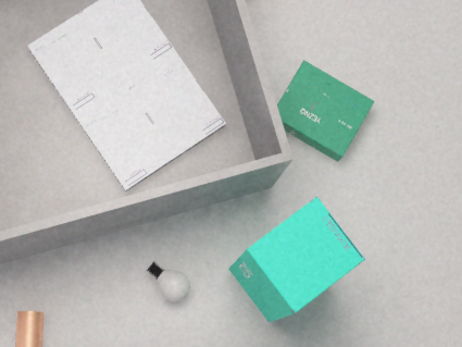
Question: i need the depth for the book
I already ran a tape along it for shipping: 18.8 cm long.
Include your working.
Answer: True size = 18.8 cm, as given
Opposite edges: (78, 14), (175, 157)
Apparent size = sqrt((175 - 78)^2 + (157 - 14)^2) = 173 px
Focal length: about 1150 px
Distance = focal length * true size / apparent size = 1150 * 18.8 / 173 = 125.0 cm
